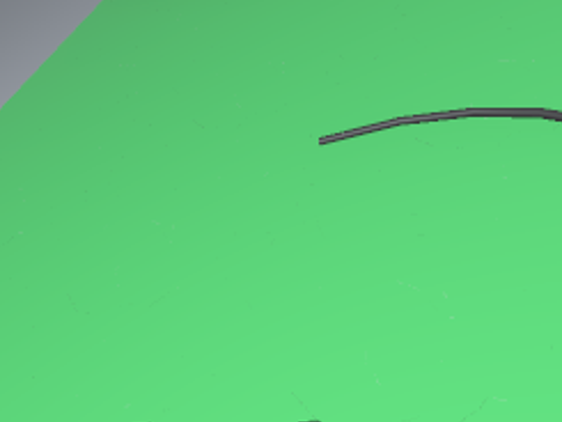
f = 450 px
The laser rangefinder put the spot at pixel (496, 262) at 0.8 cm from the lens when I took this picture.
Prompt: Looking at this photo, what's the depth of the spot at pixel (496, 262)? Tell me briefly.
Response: It looks closer to 27 cm, so I'd double-check that 0.8 cm.

